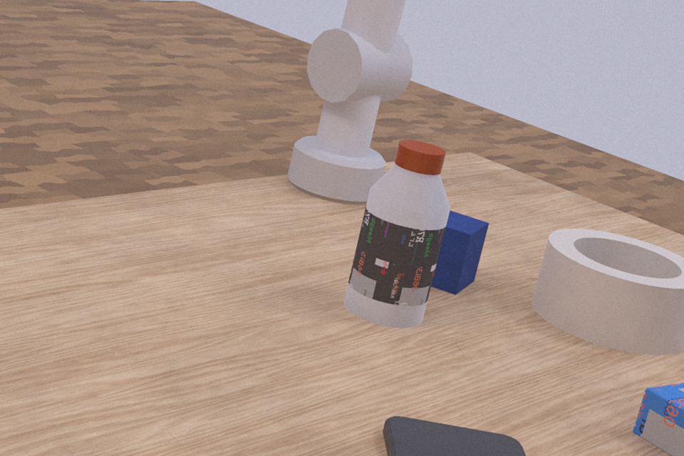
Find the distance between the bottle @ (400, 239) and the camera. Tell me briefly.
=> Maybe 952 millimetres.
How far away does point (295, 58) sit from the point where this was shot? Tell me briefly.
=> Point (295, 58) sits about 6428 millimetres away.
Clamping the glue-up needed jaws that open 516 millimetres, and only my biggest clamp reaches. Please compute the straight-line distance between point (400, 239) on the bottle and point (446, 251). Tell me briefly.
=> It's about 108 millimetres.
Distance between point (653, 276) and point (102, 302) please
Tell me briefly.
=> About 408 millimetres.
